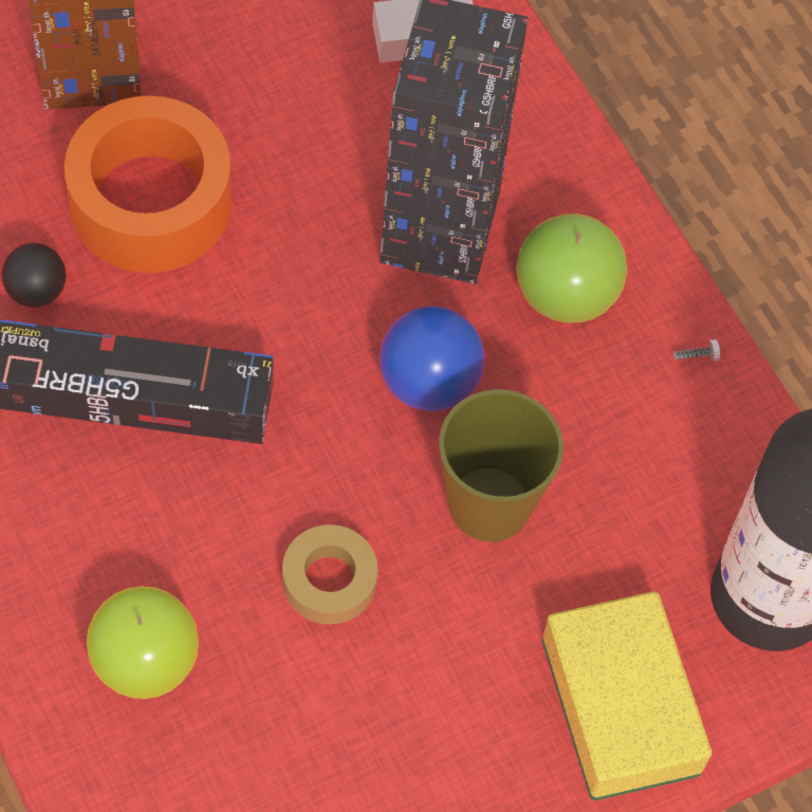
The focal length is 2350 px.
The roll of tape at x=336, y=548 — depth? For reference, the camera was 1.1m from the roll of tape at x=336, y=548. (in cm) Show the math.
Depth ≈ 110.0 cm (from the question)
There's nothing to calculate: the depth is 110.0 cm.
